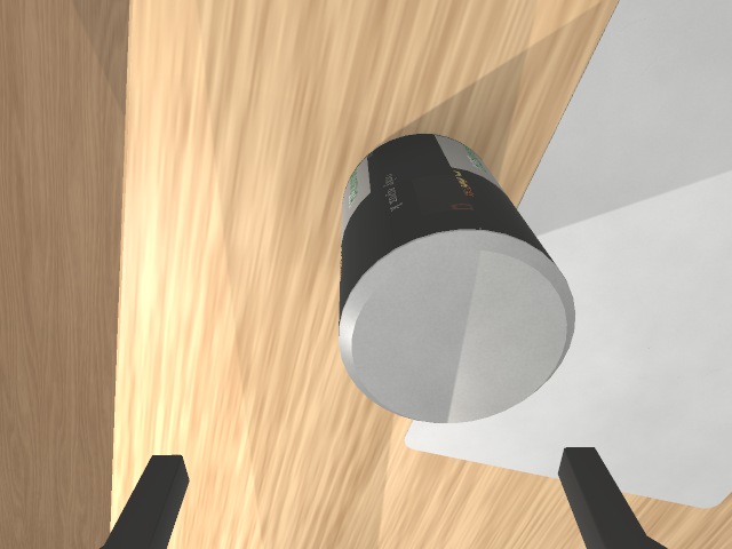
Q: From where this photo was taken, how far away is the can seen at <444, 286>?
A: About 15.1 centimetres.
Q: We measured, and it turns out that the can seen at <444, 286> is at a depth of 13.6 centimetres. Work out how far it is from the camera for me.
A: 13.6 centimetres.
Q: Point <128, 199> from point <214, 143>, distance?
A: About 4.7 centimetres.
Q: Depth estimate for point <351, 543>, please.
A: About 35.2 centimetres.
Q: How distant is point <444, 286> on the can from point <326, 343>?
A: About 14.2 centimetres.
